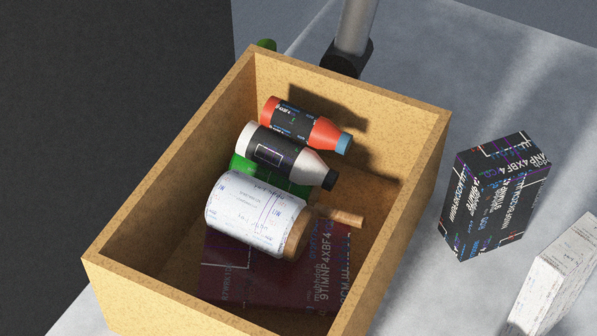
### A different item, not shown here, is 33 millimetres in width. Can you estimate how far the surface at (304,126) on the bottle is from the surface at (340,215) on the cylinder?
around 128 millimetres

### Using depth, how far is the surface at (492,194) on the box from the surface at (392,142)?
around 182 millimetres

